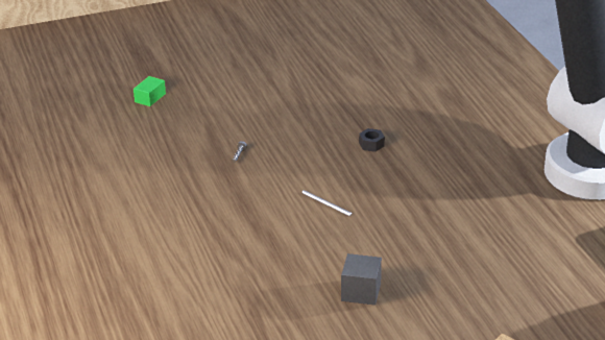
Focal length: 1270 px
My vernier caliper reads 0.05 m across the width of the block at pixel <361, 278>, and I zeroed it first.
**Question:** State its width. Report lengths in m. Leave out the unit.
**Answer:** 0.05

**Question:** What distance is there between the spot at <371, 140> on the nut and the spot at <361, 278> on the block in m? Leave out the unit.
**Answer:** 0.36

